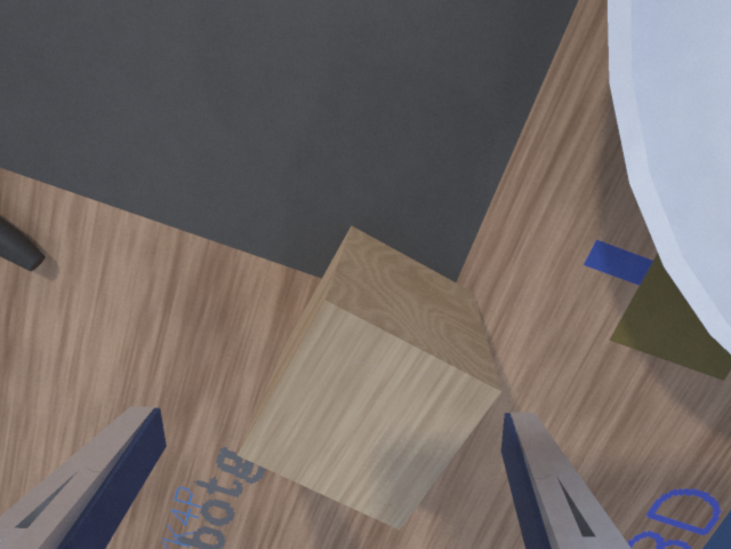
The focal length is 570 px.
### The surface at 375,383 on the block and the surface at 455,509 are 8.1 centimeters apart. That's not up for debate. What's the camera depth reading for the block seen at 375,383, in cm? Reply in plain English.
That's 9.3 cm.

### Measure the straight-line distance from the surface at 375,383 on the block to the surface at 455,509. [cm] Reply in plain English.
According to the information above, 8.1 cm.

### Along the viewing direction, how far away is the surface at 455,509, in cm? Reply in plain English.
15.5 cm.

